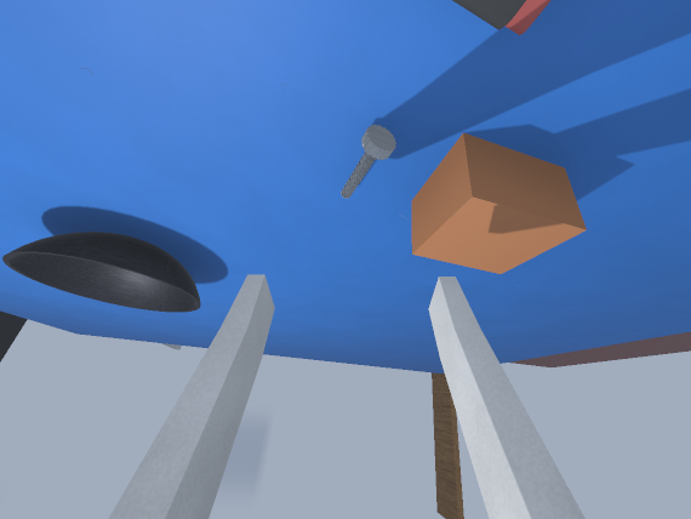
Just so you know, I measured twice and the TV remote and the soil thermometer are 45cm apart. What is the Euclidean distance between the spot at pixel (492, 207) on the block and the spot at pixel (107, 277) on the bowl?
34.5cm.

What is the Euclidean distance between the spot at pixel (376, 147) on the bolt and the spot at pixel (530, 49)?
6cm.

